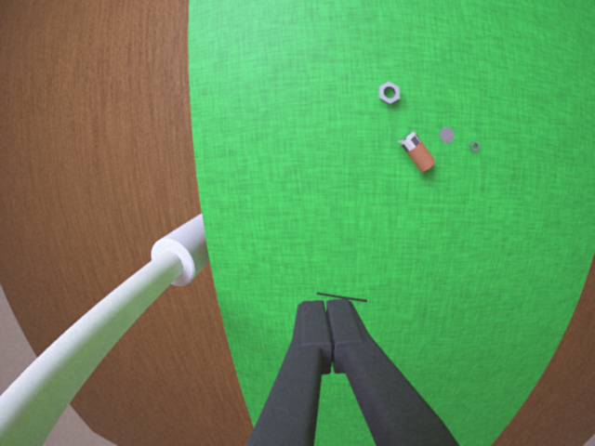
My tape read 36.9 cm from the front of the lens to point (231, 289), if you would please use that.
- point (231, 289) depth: 36.9 cm
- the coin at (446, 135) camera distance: 26.4 cm
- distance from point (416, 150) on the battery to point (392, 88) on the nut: 7.1 cm
